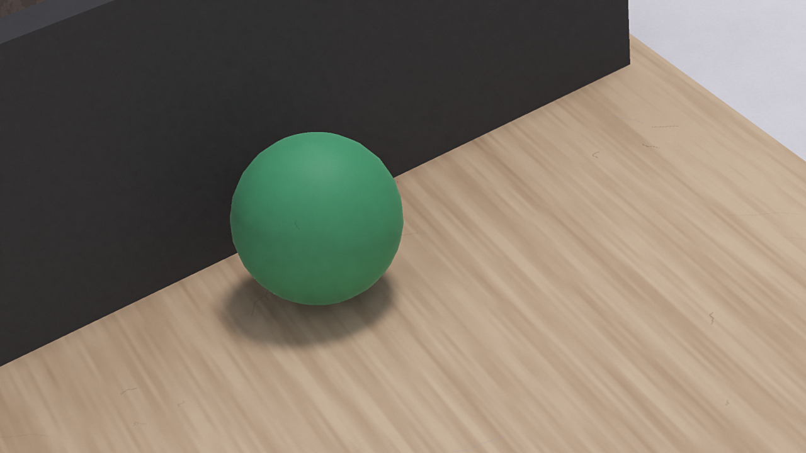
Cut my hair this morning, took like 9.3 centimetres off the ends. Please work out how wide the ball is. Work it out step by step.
Distance ≈ 48.0 cm
Opposite edges: (230, 218), (403, 218)
Size in the image = 403 - 230 = 173 px
Focal length ≈ 2120 px
Real size = distance · size in the image / focal length = 48.0 · 173 / 2120 = 3.9 cm
